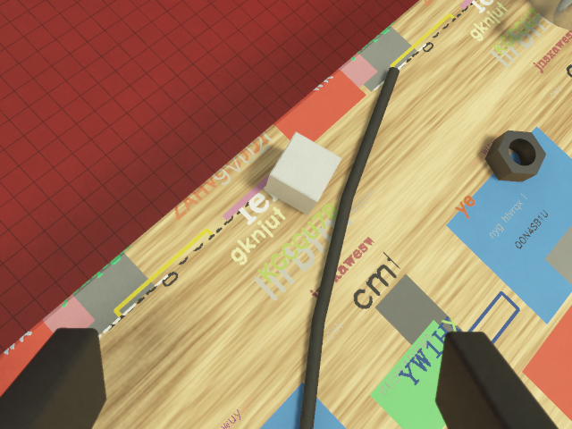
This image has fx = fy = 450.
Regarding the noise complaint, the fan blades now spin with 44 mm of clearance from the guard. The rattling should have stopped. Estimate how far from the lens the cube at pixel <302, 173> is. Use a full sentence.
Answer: The cube at pixel <302, 173> sits 221 mm from the camera.
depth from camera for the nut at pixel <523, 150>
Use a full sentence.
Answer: The distance from the camera to the nut at pixel <523, 150> is 266 mm.
